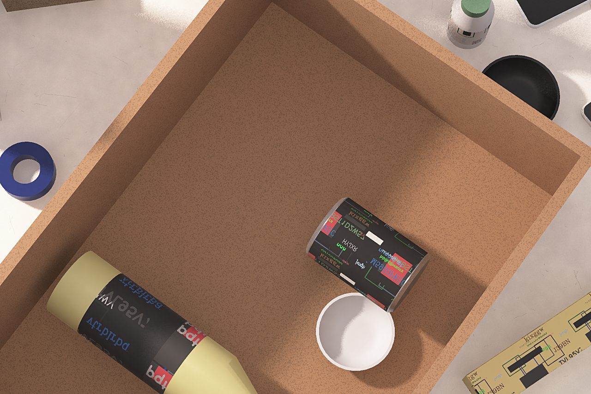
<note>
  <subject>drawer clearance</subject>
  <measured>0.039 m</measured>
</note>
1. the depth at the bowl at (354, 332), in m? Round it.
1.6
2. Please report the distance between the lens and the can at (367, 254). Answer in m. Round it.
1.6
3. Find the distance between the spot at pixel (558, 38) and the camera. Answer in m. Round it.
1.7
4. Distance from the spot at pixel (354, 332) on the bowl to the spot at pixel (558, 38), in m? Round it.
0.4
